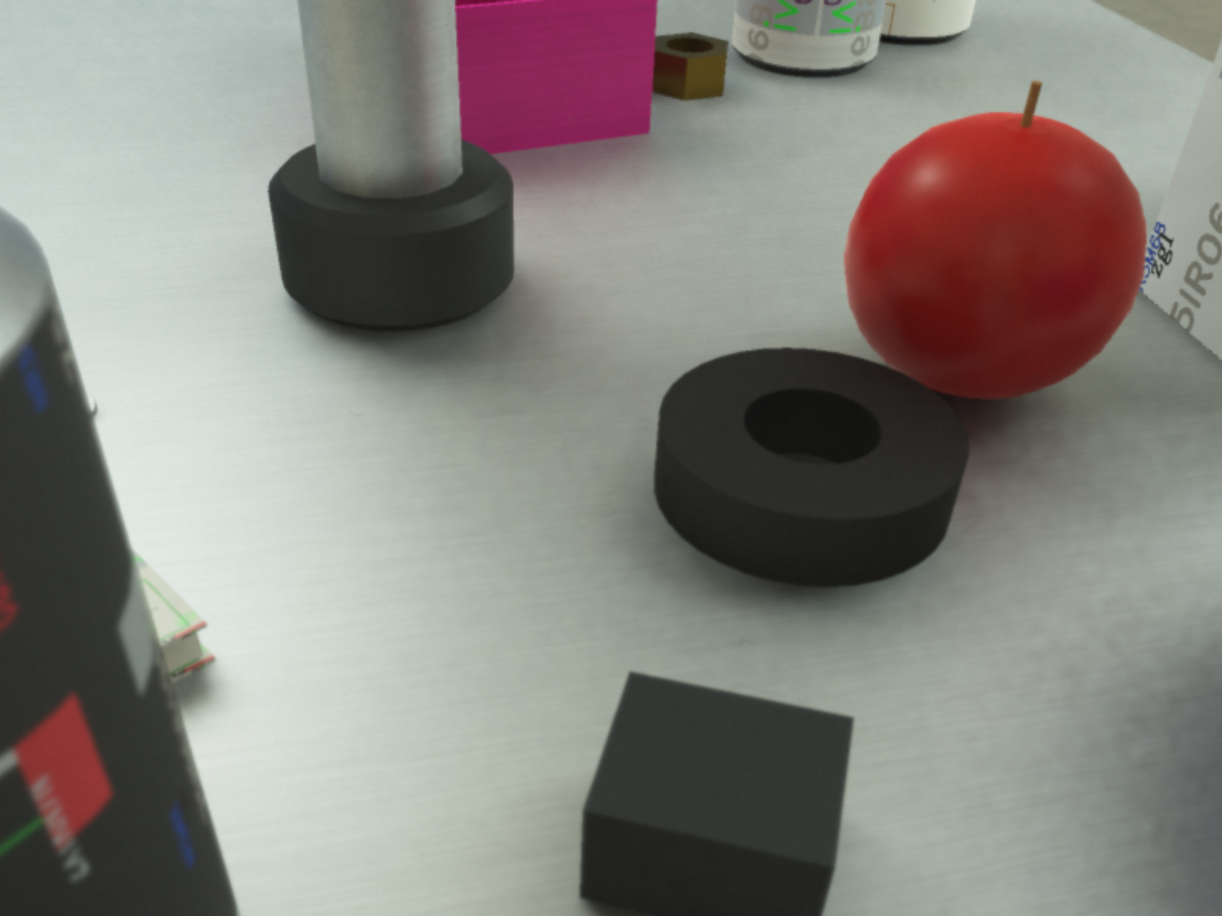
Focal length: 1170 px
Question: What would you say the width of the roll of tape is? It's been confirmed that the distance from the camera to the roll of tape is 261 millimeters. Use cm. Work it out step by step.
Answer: Distance from the camera ≈ 26.1 cm (as stated)
Edge pixels: (657, 442), (957, 492)
Apparent size = √((957 - 657)² + (492 - 442)²) = 304 px
Real size = distance from the camera × apparent size / focal length = 26.1 × 304 / 1170 = 6.8 cm
